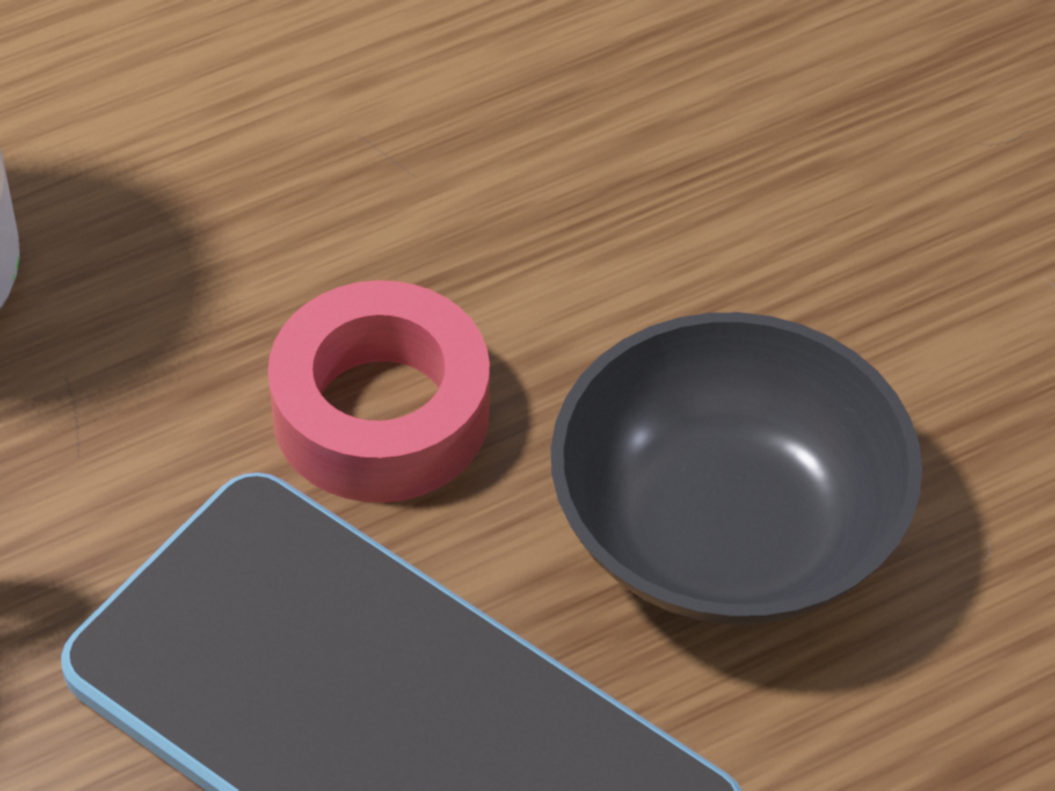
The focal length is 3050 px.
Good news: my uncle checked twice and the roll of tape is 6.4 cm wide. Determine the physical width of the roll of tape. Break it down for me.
Real span = 6.4 cm (from the question)
There's nothing to calculate: the width is 6.4 cm.
